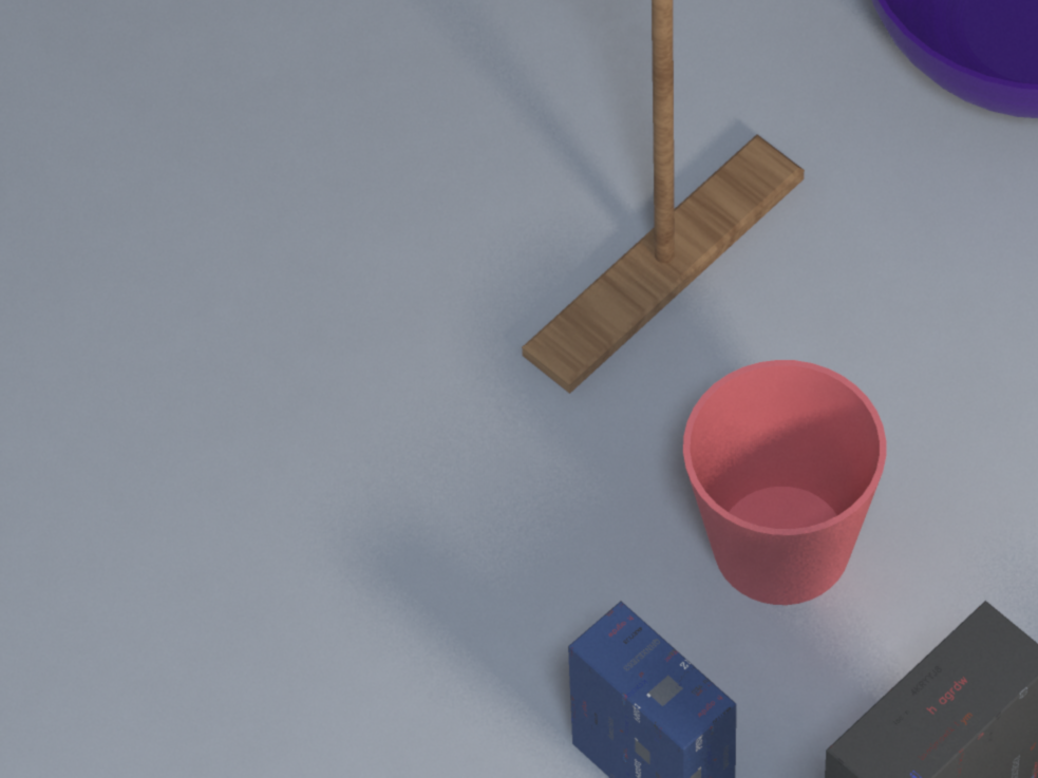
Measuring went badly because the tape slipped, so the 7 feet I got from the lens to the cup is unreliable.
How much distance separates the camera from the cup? 7.6 feet.
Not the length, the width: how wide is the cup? 0.3 feet.
